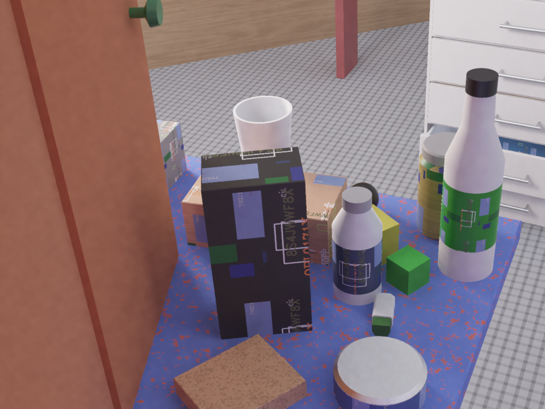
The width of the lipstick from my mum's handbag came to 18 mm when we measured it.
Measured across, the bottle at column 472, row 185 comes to 58 mm.
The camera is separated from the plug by 809 mm.
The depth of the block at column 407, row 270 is 839 mm.
